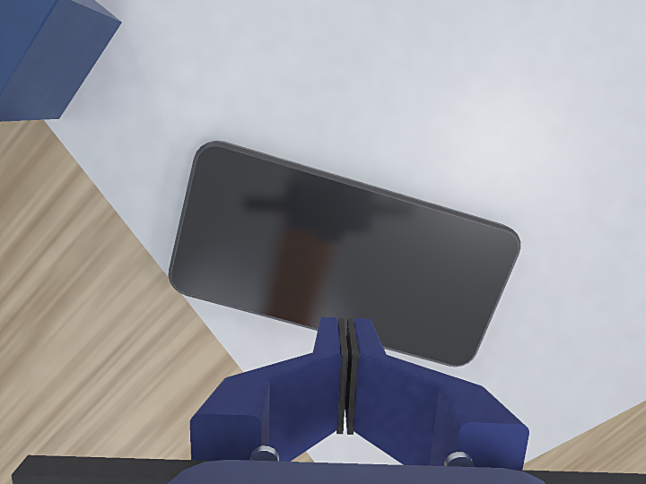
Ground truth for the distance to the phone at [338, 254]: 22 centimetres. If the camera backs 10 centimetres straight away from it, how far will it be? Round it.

32 centimetres

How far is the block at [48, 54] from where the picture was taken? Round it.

17 centimetres

